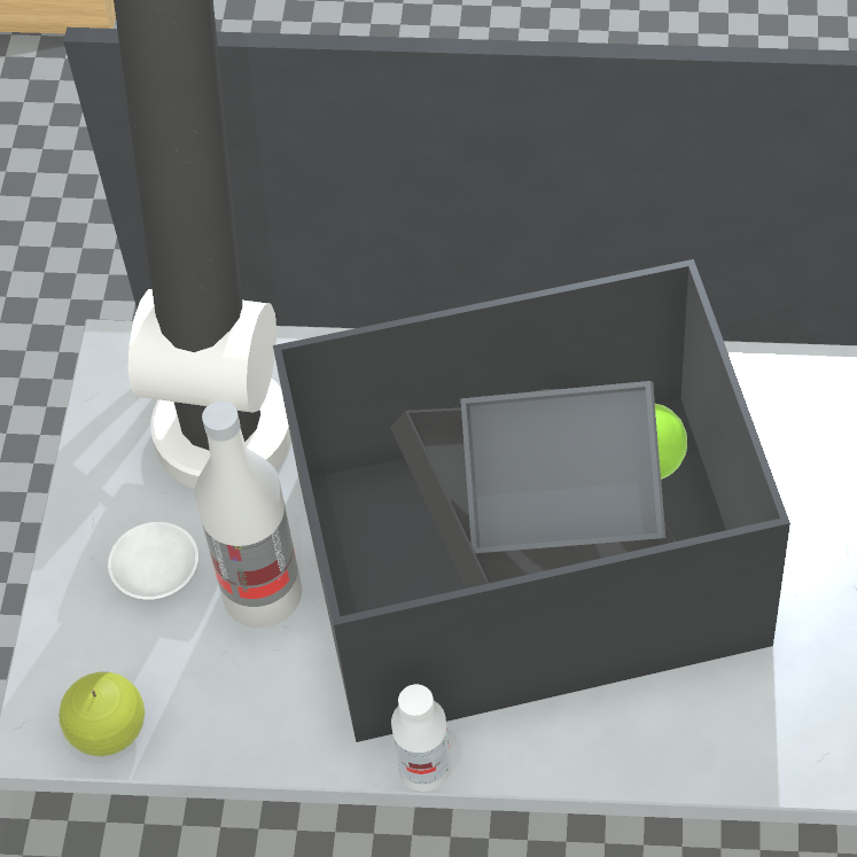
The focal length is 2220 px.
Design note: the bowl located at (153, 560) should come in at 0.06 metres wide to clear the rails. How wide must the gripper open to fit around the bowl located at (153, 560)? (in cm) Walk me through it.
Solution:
Distance ≈ 213.6 cm
Edge pixels: (108, 561), (197, 561)
Size in pixels = 197 - 108 = 89 px
Real size = distance · size in pixels / focal length = 213.6 · 89 / 2220 = 8.6 cm
